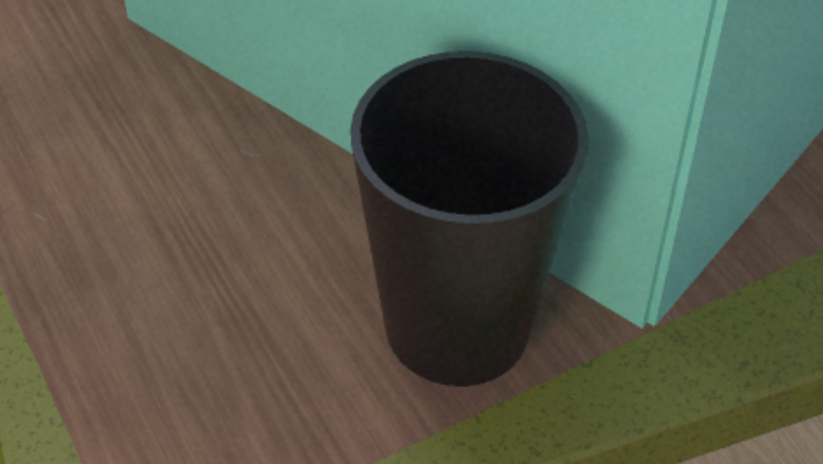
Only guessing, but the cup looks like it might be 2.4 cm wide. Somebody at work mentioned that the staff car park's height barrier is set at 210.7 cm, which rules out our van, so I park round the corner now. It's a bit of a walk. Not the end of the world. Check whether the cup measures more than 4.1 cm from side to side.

Yes

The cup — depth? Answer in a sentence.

Measured from the camera, the cup is 49.4 cm away.

